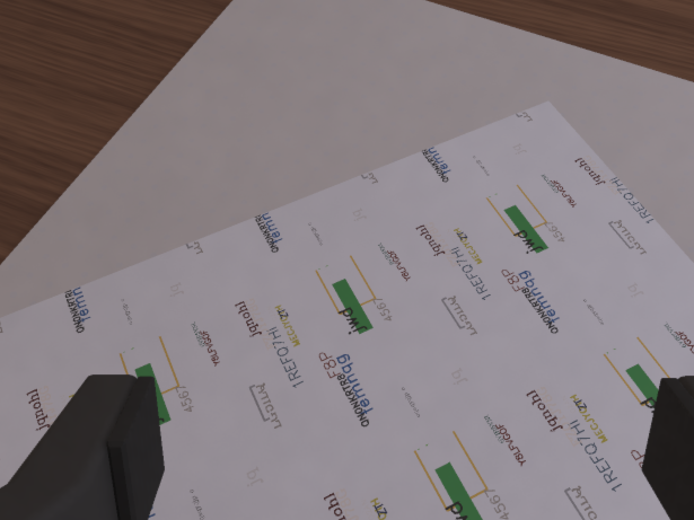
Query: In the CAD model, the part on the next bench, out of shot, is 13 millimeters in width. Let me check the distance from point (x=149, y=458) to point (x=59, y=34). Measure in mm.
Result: ~313 millimeters
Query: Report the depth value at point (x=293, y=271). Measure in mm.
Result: Point (x=293, y=271) sits about 274 millimeters away.
